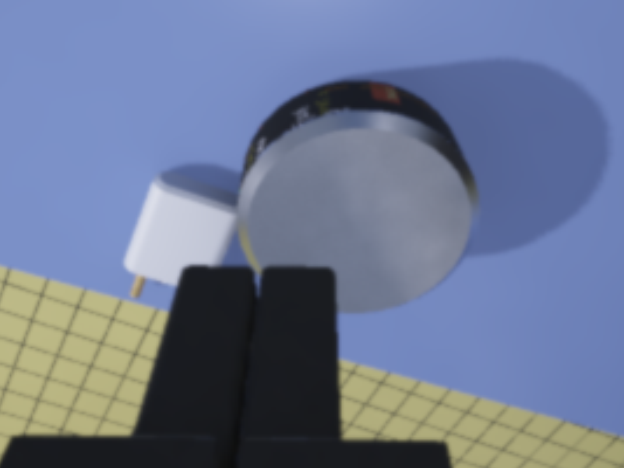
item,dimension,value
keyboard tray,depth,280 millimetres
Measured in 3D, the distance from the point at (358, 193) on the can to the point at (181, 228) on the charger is 74 millimetres.
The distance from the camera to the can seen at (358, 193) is 214 millimetres.
